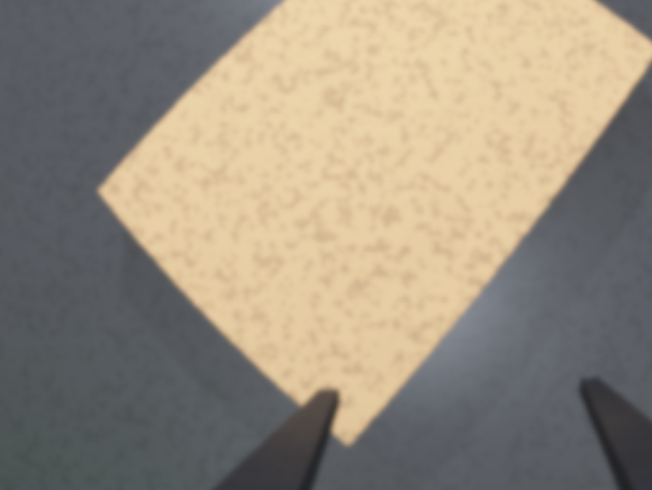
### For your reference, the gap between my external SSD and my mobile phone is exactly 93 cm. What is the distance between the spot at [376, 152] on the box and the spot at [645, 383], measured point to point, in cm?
16.8 cm or so.

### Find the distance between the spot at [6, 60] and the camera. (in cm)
That's 30.5 cm.

